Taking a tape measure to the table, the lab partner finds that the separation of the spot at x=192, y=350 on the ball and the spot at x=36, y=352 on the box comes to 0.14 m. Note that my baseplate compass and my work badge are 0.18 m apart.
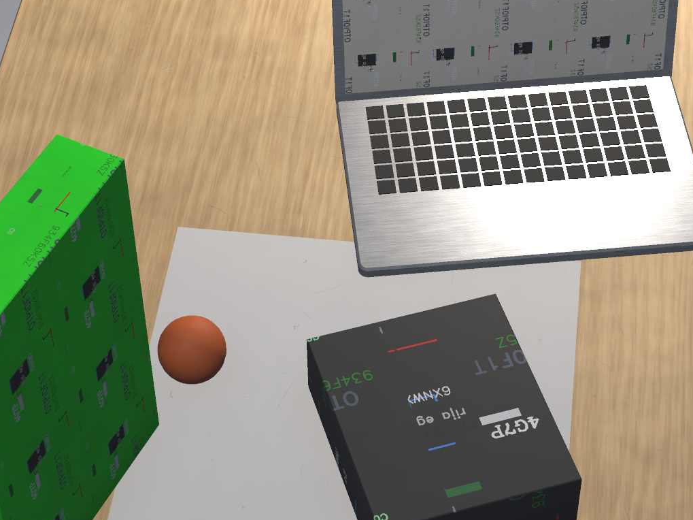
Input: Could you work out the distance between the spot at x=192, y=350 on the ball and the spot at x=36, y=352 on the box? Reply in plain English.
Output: The segment joining the spot at x=192, y=350 on the ball and the spot at x=36, y=352 on the box has a length of 0.14 m.
